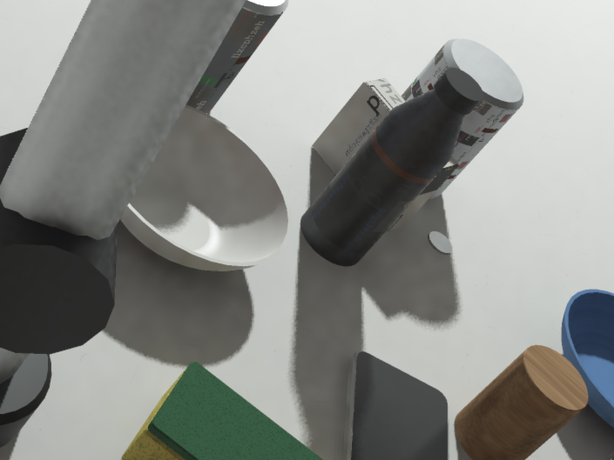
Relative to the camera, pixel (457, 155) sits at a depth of 1113 mm.
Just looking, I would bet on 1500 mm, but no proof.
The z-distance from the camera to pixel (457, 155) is 1113 mm.
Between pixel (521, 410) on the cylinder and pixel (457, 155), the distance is 246 mm.
